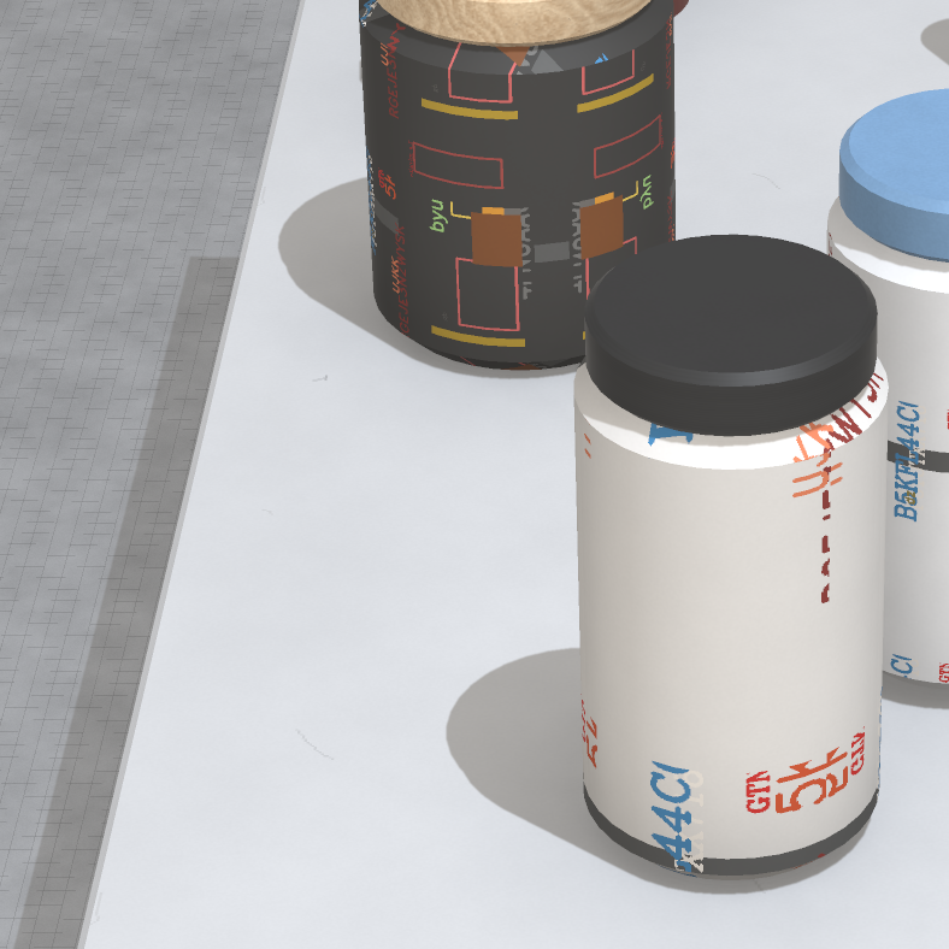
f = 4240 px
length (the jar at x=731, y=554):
138 mm
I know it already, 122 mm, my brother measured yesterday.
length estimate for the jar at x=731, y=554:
122 mm
